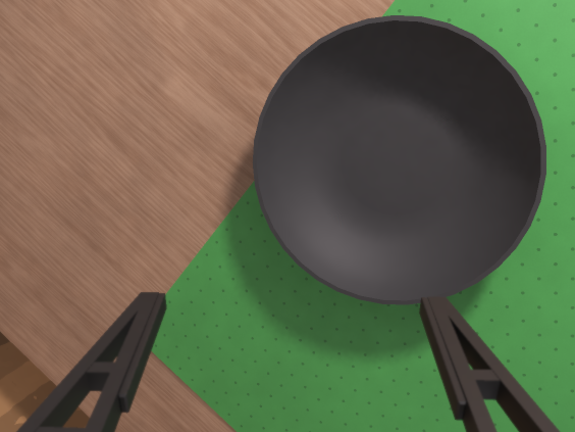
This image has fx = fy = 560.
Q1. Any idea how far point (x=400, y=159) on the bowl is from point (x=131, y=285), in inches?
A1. approx. 10 inches

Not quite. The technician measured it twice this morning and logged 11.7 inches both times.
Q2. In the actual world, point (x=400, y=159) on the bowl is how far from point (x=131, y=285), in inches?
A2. 11.7 inches

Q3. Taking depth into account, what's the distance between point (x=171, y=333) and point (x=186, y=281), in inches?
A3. approx. 2.4 inches

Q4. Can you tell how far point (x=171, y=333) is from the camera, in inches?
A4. approx. 22.2 inches

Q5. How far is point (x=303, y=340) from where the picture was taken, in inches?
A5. approx. 20.5 inches

